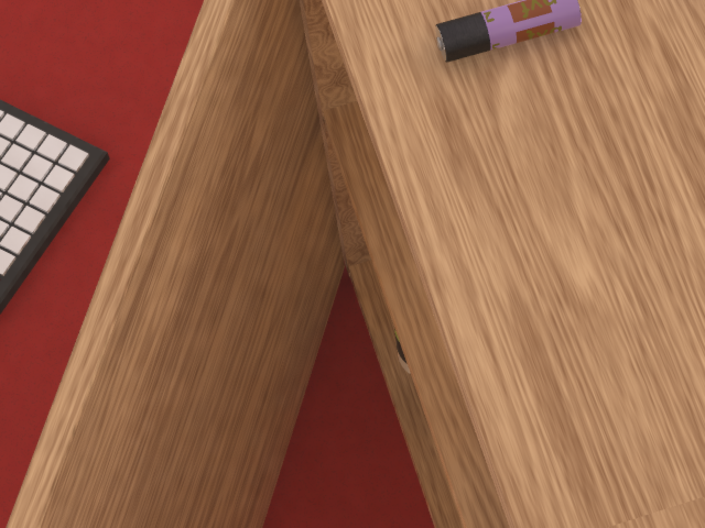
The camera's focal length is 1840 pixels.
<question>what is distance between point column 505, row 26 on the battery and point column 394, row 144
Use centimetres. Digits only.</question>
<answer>7.4</answer>
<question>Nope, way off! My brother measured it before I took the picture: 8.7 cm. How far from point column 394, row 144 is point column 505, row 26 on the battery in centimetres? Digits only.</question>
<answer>8.7</answer>
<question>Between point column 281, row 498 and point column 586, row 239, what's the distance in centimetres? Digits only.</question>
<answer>56.8</answer>
